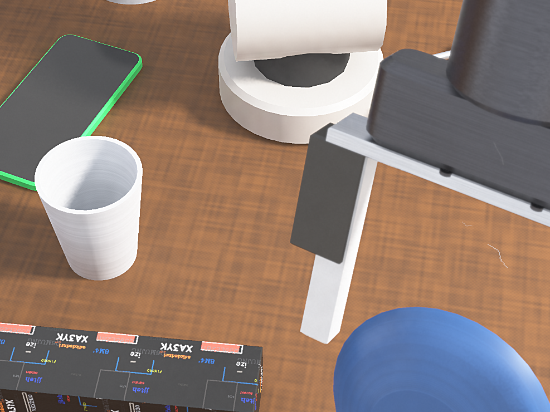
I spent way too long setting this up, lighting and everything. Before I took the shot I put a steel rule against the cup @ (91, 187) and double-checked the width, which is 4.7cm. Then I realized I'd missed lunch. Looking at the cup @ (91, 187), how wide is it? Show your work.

Real size = 4.7 cm (given)
So the width is 4.7 cm.
